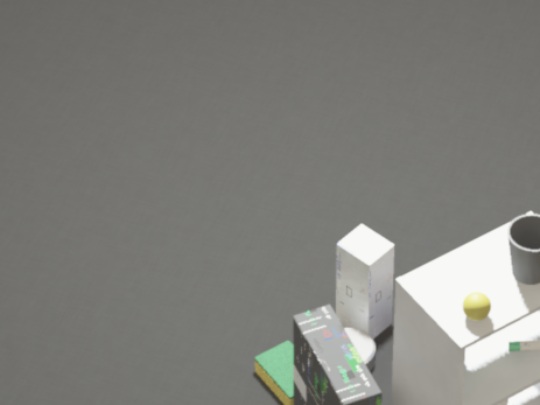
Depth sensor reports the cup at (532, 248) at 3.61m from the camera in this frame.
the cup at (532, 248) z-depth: 3.61m.
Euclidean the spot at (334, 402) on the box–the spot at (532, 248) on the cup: 0.37m.
